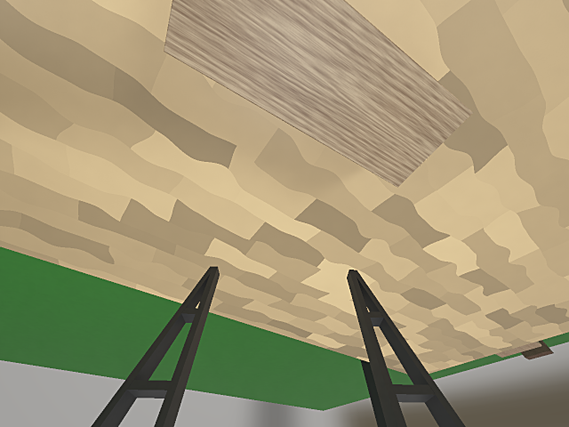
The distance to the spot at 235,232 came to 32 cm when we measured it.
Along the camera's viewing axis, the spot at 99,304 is 245.7 cm out.
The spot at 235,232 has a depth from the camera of 32 cm.
